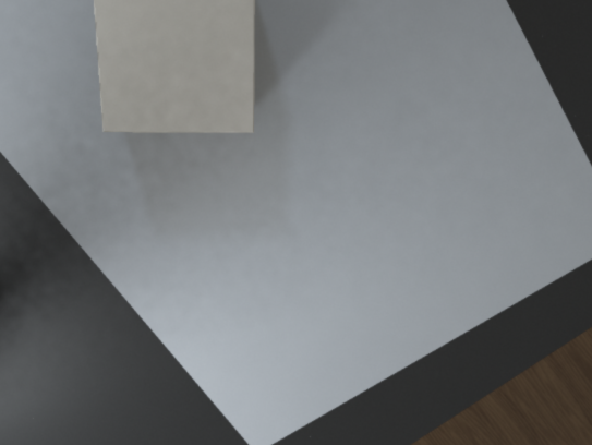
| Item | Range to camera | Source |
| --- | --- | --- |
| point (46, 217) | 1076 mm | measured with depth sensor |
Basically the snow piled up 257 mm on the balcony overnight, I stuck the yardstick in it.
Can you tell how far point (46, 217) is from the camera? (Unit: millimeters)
1076 mm
